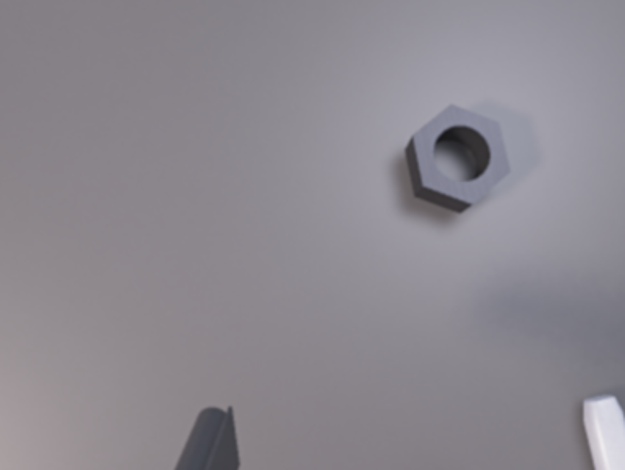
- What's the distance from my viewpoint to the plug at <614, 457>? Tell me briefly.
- The plug at <614, 457> sits about 195 millimetres away.
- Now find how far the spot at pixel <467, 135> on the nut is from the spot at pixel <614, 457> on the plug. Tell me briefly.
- I get 122 millimetres.
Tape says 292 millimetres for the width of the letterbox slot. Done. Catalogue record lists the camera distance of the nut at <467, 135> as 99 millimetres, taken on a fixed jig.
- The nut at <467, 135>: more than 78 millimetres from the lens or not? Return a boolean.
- true
